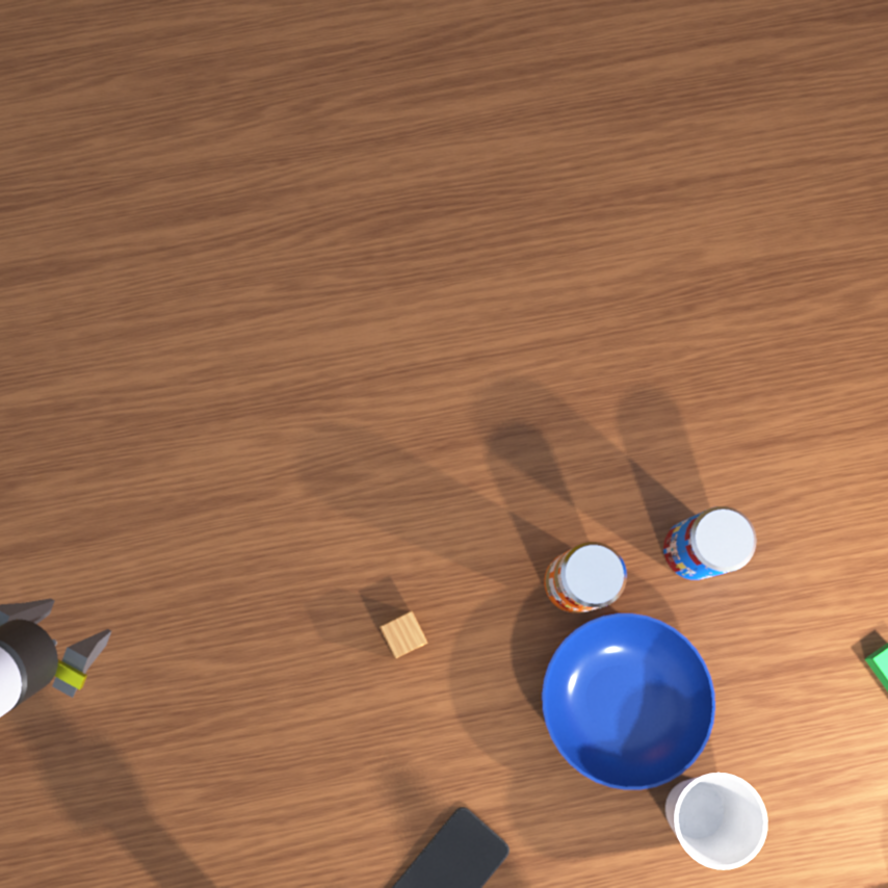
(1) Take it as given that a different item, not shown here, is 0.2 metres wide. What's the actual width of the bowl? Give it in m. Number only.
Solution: 0.2
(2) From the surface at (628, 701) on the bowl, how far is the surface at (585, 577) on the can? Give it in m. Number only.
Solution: 0.2
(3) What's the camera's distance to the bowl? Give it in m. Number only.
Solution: 1.3
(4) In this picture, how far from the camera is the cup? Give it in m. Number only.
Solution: 1.3
